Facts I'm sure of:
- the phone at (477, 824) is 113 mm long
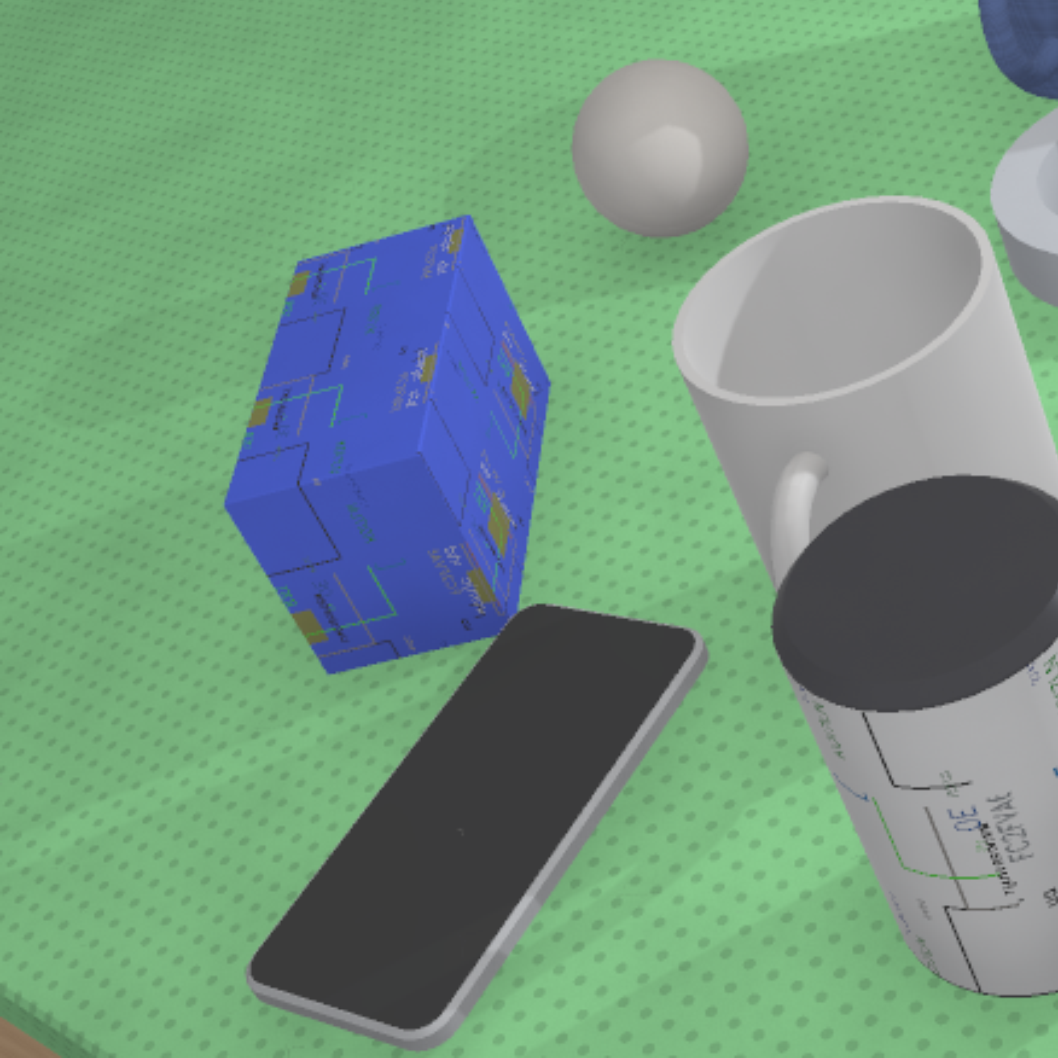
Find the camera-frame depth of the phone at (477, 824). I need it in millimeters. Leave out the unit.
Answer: 490
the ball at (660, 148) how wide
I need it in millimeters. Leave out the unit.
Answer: 47
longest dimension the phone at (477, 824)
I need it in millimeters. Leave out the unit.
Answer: 113
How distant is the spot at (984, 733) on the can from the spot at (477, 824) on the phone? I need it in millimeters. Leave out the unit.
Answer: 155
